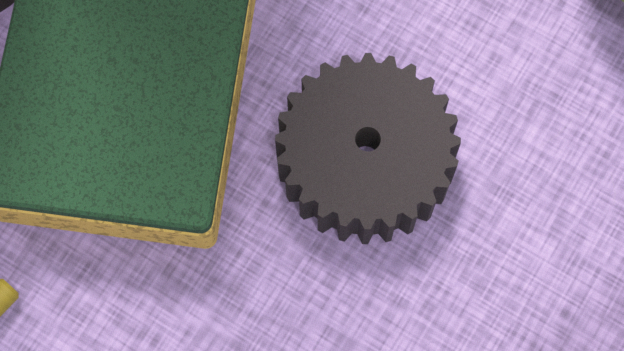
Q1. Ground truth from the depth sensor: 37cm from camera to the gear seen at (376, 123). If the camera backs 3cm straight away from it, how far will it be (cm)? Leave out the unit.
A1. 40

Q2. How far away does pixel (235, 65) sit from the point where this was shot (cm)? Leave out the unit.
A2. 37

